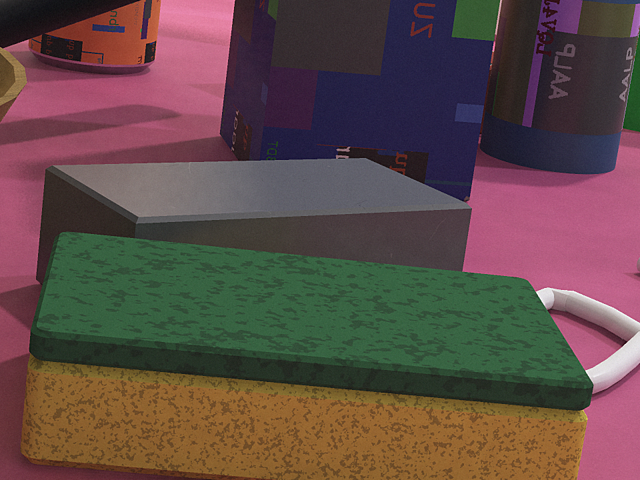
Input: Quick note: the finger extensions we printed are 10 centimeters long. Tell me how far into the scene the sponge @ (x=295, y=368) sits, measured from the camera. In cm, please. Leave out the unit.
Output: 33.6
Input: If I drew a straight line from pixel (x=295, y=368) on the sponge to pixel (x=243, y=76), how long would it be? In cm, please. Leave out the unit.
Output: 28.2
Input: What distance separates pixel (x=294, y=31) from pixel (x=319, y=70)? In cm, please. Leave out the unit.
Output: 1.5
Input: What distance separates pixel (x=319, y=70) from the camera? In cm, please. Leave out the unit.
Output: 56.6
